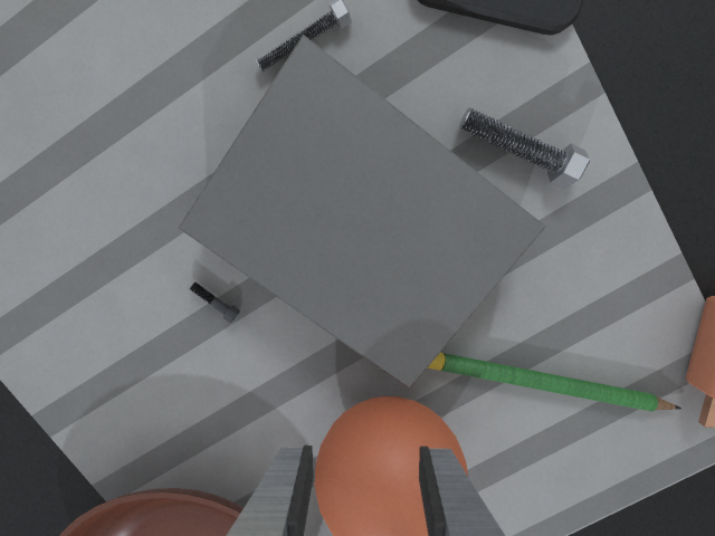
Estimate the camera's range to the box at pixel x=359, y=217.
about 6.3in
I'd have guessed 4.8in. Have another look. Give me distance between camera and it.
about 6.3in
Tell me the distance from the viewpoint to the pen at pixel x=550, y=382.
about 7.9in
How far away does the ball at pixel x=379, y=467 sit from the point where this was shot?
about 6.2in
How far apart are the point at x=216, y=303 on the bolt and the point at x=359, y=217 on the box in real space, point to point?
about 3.3in
